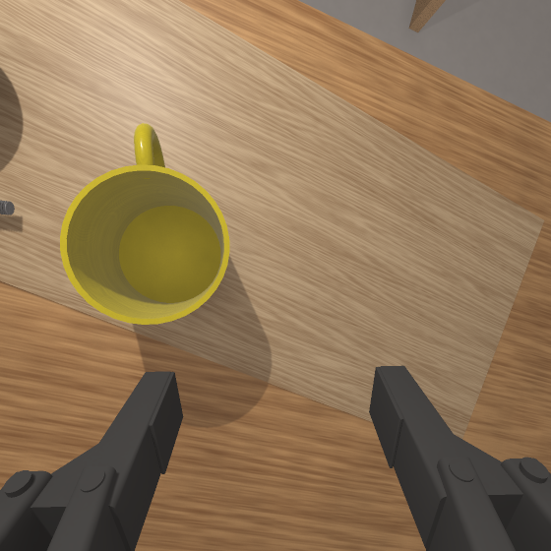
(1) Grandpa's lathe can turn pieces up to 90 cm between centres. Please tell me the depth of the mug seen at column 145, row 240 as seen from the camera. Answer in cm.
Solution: 23.8 centimetres
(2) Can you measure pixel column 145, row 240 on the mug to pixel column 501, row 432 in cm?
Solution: 39.4 centimetres
